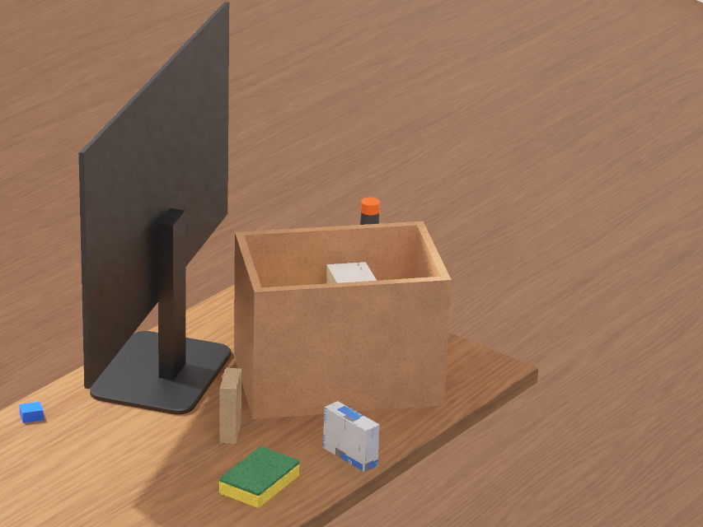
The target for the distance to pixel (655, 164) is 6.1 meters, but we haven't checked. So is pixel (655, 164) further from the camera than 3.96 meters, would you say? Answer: yes
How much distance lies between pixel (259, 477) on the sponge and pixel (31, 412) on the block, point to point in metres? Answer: roughly 0.4 meters
